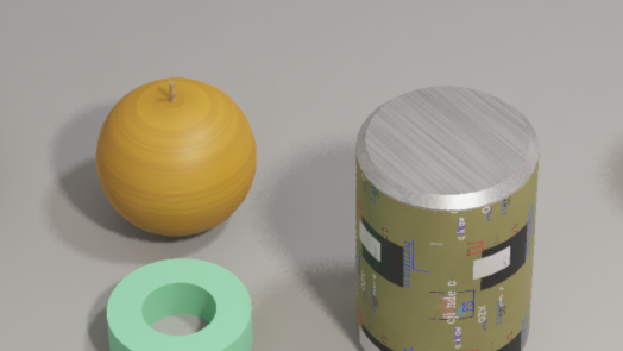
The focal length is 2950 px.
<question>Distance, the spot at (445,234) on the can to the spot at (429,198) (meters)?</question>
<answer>Roughly 0.018 meters.</answer>
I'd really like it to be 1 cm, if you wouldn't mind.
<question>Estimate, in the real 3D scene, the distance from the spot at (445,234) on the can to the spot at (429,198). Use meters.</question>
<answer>Roughly 0.018 meters.</answer>
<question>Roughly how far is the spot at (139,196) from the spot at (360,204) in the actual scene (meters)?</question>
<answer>Roughly 0.12 meters.</answer>
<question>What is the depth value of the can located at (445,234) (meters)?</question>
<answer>Roughly 1.177 meters.</answer>
